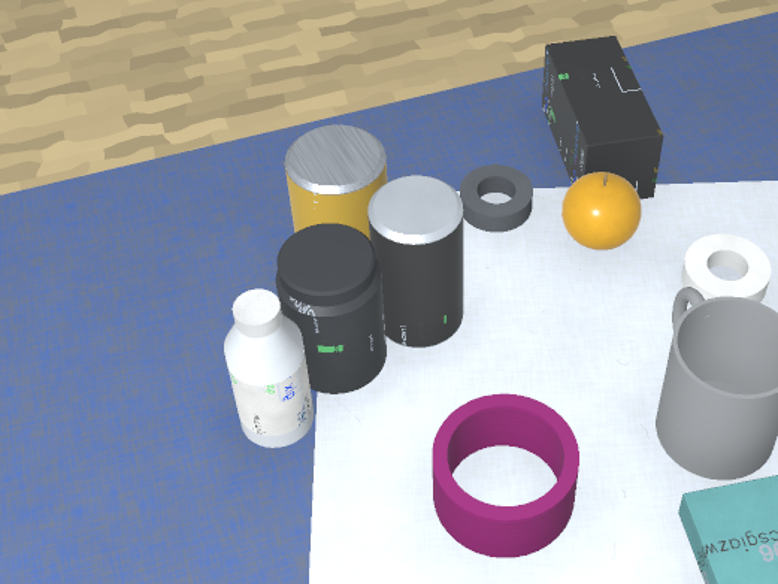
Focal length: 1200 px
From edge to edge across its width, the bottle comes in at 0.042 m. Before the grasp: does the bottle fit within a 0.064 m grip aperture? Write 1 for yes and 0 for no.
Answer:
1
